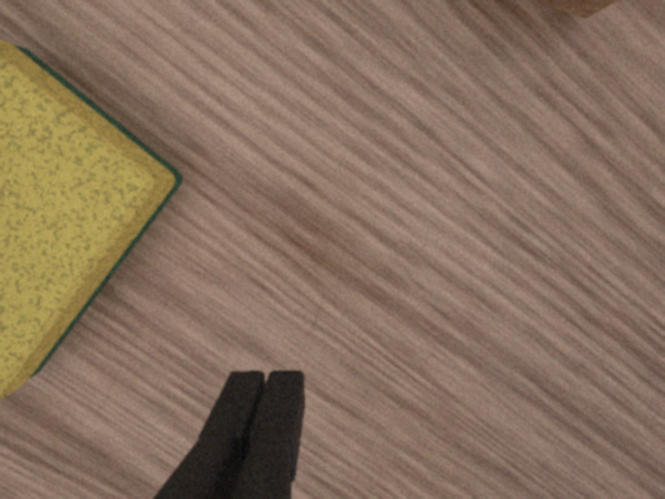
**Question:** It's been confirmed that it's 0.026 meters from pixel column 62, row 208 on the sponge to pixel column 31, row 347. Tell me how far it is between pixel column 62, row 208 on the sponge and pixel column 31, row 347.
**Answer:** The answer is 0.026 meters.

